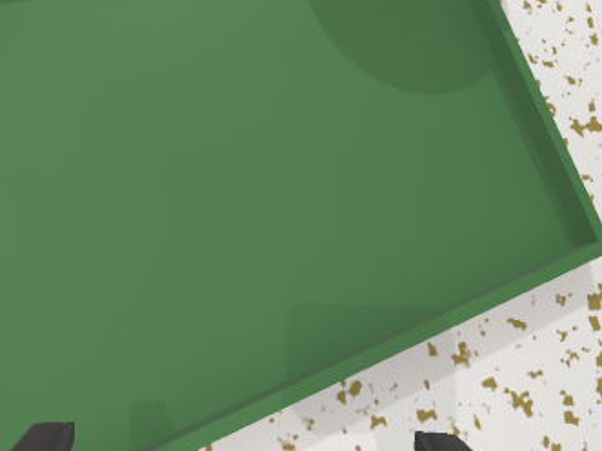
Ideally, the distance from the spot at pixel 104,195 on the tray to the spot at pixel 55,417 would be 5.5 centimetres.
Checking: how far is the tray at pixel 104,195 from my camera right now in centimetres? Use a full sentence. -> Relative to the camera, the tray at pixel 104,195 sits at a depth of 19.9 centimetres.
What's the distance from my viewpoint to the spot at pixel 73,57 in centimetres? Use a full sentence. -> The distance from the camera to the spot at pixel 73,57 is 20.1 centimetres.
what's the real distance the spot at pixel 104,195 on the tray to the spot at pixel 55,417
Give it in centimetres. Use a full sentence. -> Going straight from the spot at pixel 104,195 on the tray to the spot at pixel 55,417 covers 6.7 centimetres.
